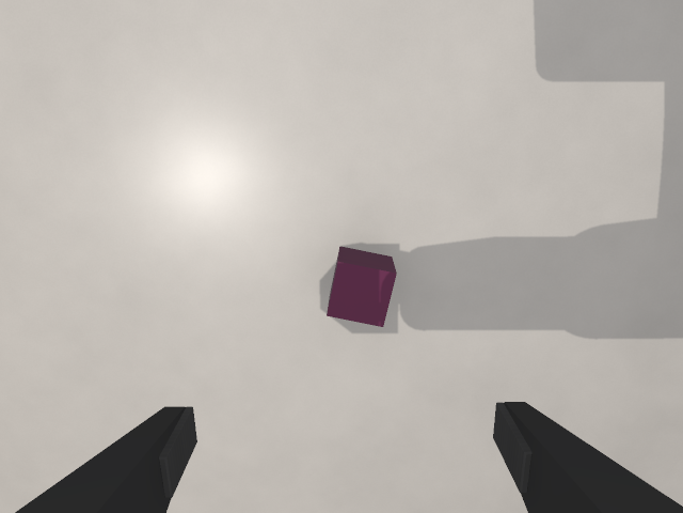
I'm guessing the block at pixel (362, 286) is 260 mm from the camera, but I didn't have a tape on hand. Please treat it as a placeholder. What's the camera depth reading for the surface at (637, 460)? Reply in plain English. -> It's about 287 mm away.
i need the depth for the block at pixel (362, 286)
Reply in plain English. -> 228 mm.
